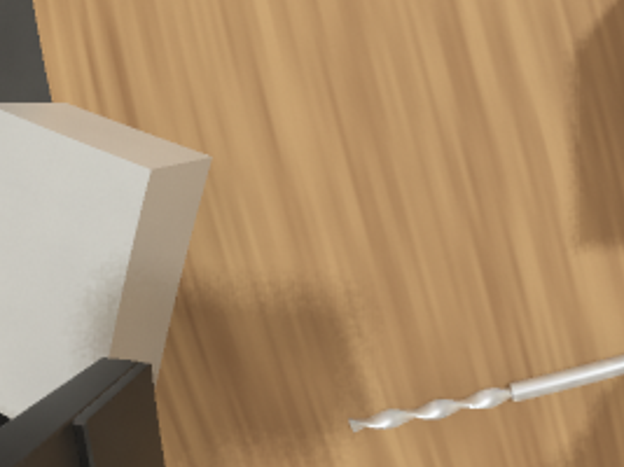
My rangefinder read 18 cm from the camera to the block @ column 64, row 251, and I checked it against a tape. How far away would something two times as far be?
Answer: 36 cm
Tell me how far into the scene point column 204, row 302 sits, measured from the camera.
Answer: 22.2 cm
